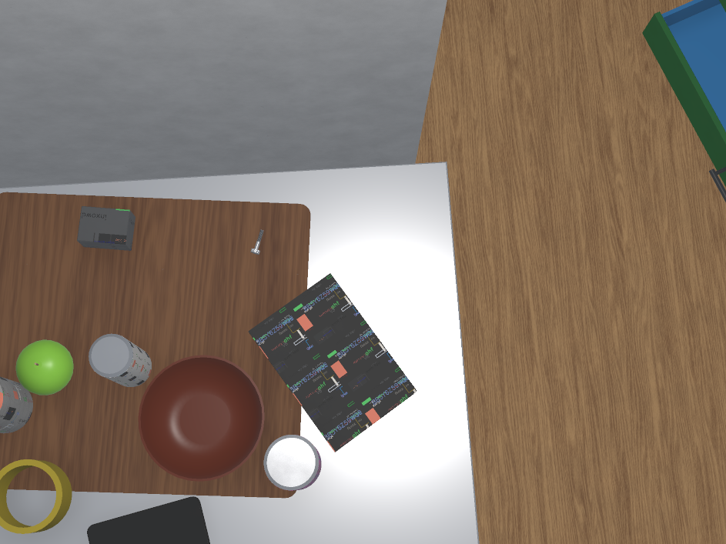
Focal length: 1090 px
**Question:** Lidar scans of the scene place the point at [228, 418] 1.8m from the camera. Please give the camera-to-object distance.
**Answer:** According to the information above, 1.8m.

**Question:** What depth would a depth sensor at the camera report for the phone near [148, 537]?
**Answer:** The camera is 1.76m from the phone near [148, 537].

